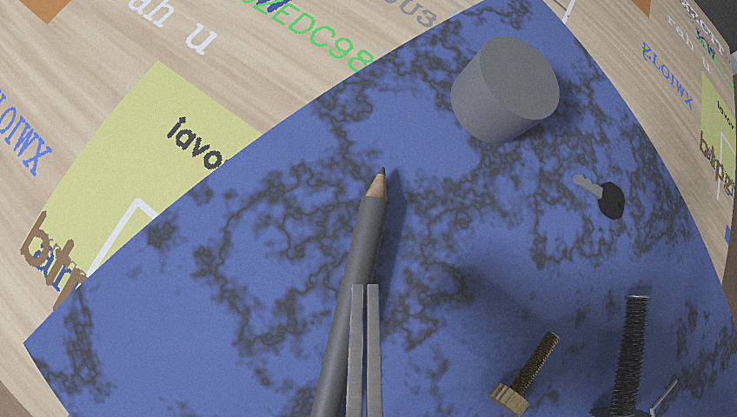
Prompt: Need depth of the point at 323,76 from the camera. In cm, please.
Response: 17.1 cm

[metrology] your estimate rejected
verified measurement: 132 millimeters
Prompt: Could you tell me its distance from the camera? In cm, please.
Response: 13.2 cm

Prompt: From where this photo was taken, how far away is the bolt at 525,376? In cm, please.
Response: 11.6 cm

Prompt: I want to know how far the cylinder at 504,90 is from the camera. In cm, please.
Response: 11.6 cm

